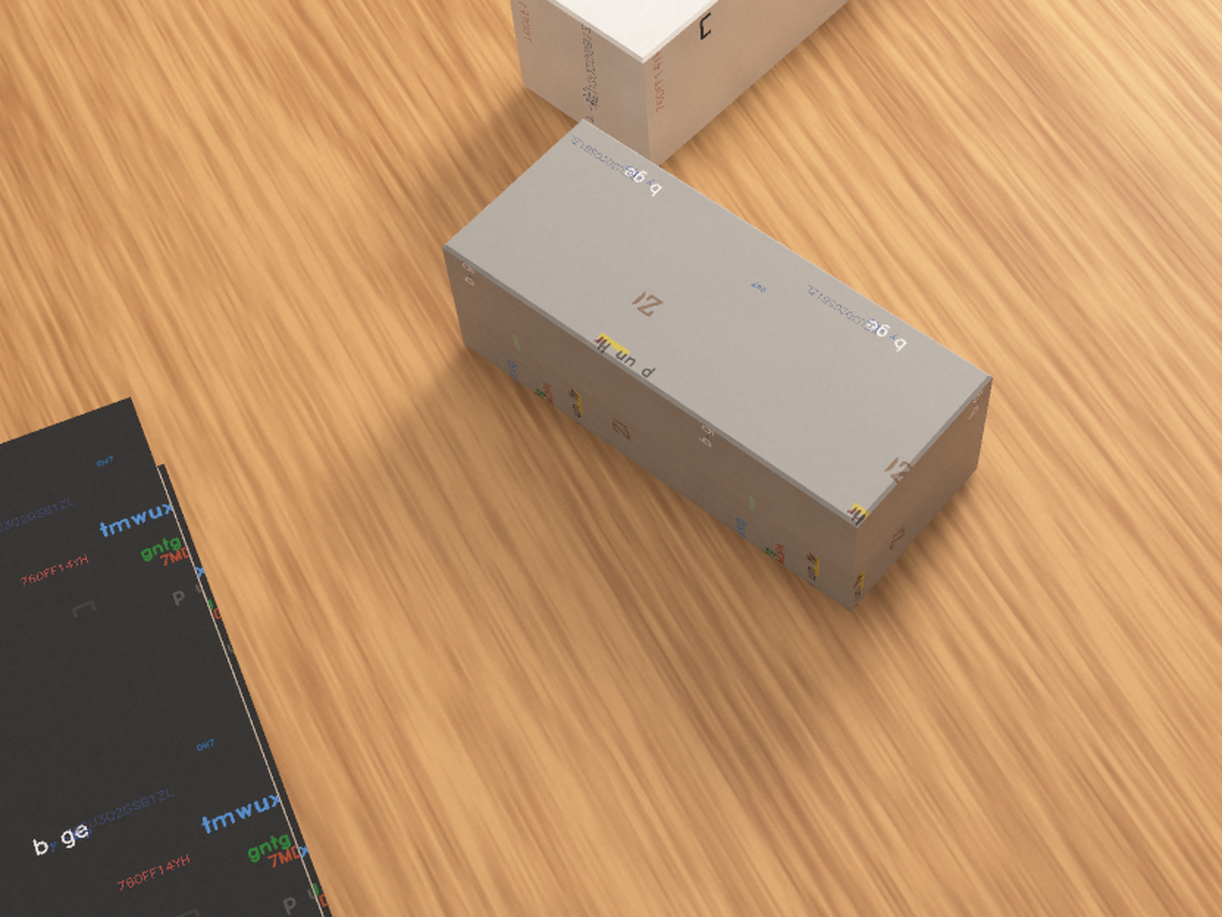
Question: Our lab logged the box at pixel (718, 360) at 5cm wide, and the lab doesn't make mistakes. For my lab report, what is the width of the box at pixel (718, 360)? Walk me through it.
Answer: Physical size ≈ 5.0 cm (your figure)
There's nothing to calculate: the width is 5.0 cm.
